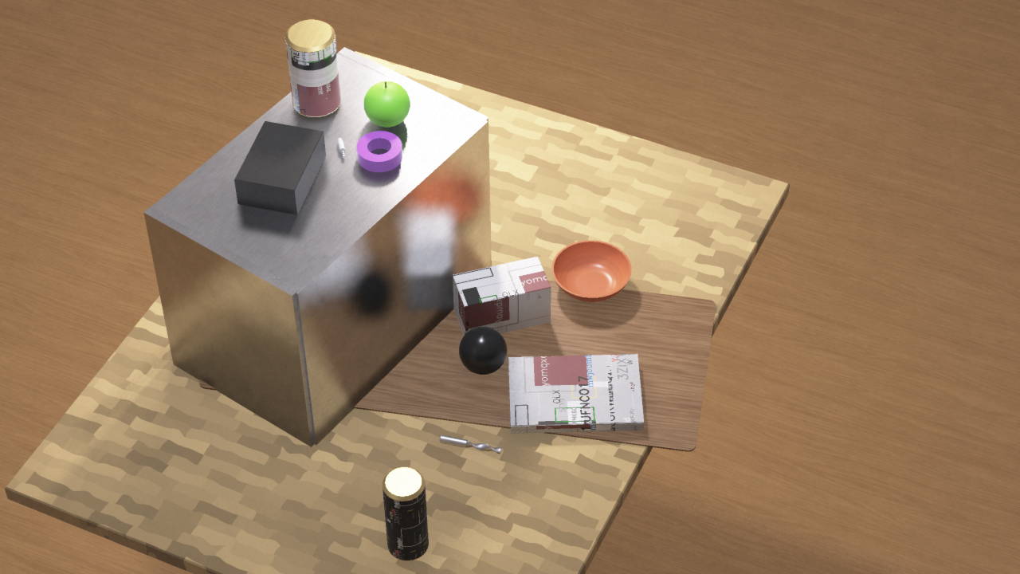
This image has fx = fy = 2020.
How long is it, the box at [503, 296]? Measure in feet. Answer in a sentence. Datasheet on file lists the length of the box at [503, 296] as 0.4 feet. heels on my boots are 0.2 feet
I'll go with the given 0.4 feet.
